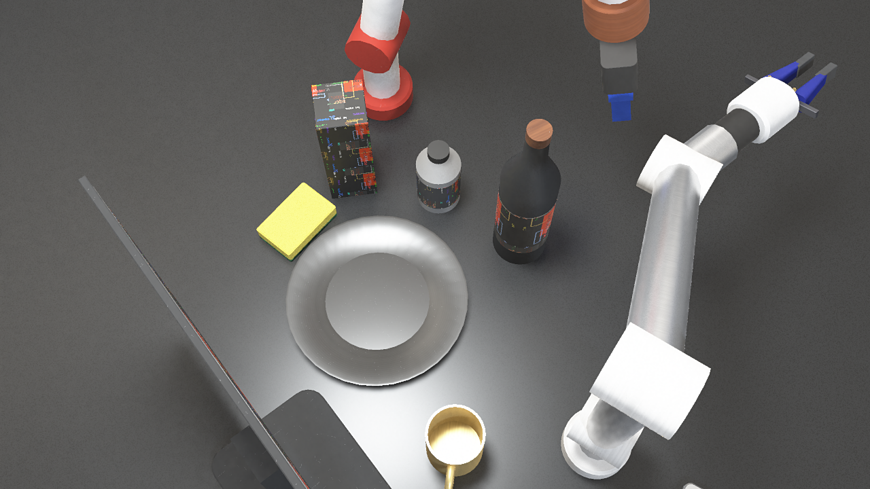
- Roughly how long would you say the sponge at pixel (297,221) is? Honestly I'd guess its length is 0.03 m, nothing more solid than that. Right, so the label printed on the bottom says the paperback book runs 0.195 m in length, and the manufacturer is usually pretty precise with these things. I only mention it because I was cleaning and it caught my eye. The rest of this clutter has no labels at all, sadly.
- 0.102 m
